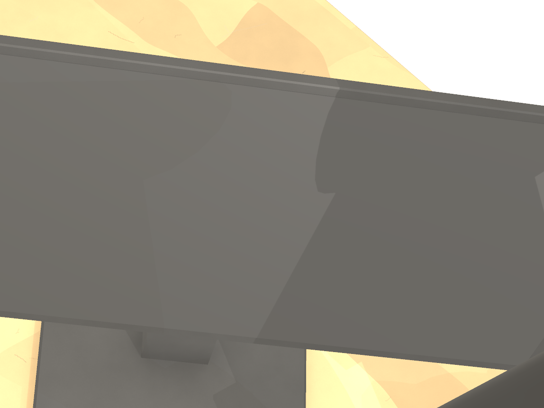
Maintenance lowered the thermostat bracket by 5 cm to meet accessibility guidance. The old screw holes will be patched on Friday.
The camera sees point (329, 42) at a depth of 162 cm.
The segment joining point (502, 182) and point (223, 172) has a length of 19 cm.
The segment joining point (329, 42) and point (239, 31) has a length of 9 cm.
